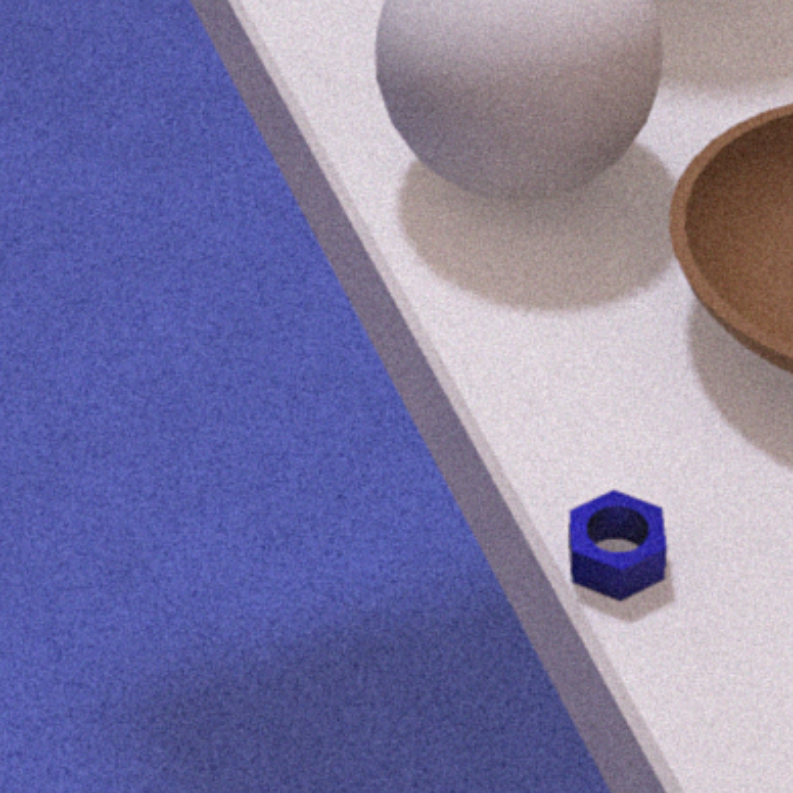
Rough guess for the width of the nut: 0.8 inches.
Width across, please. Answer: around 0.6 inches
